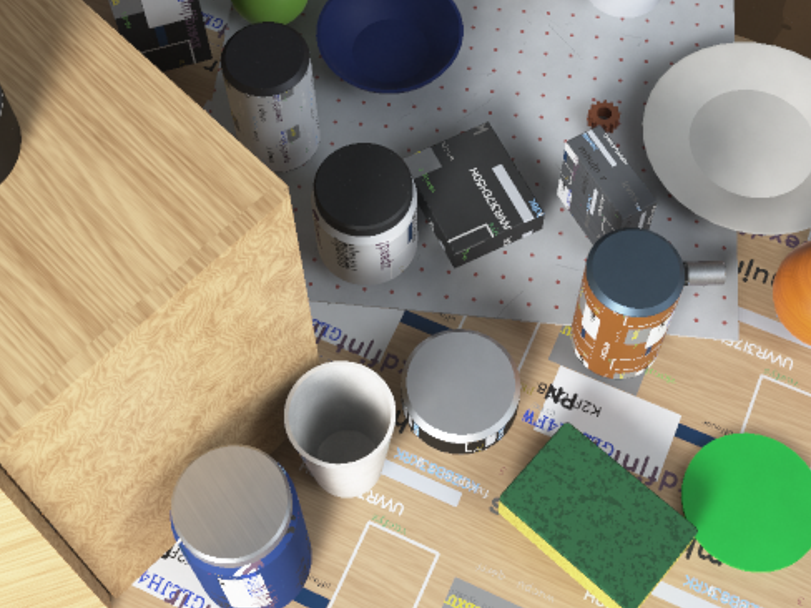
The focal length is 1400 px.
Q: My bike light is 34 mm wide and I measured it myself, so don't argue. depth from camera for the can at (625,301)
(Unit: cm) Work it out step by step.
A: Physical size ~ 6.2 cm
Edges: (580, 288), (670, 318)
Size in the image = sqrt((670 - 580)**2 + (318 - 288)**2) = 95 px
Depth = focal length * physical size / size in the image = 1400 * 6.2 / 95 = 91.4 cm
